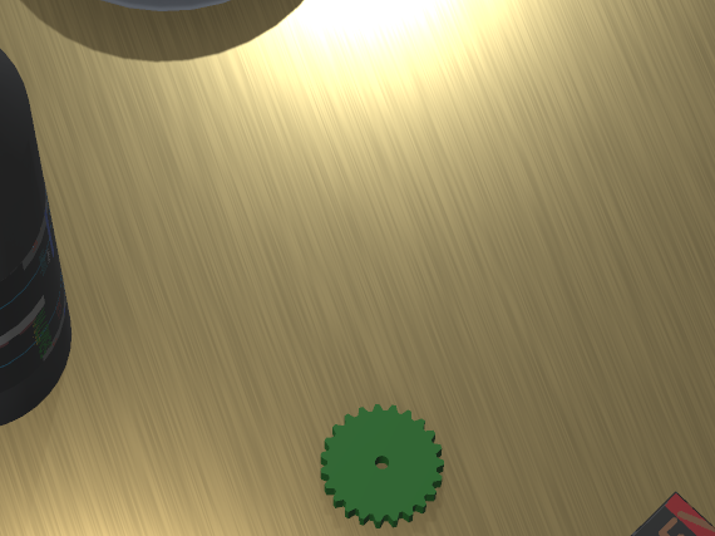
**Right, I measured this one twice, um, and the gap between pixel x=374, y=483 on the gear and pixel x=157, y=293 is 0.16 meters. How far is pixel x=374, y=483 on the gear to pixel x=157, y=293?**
It comes to 0.16 meters.

